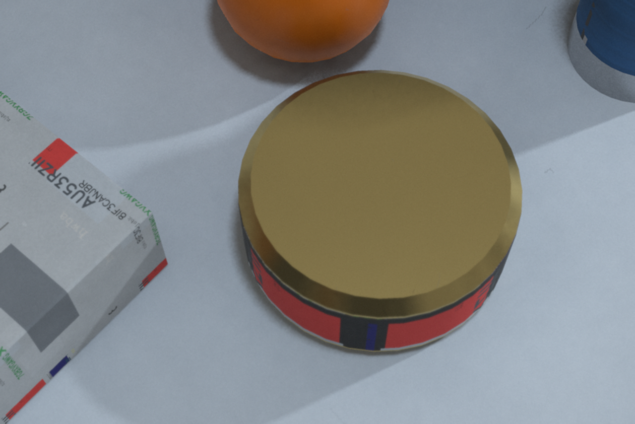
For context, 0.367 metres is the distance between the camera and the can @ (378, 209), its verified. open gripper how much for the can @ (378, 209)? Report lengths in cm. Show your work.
Depth = 36.7 cm (your figure)
Opposite edges: (239, 210), (521, 210)
Apparent size = 521 - 239 = 282 px
Focal length: about 1020 px
Actual size = depth * apparent size / focal length = 36.7 * 282 / 1020 = 10.1 cm
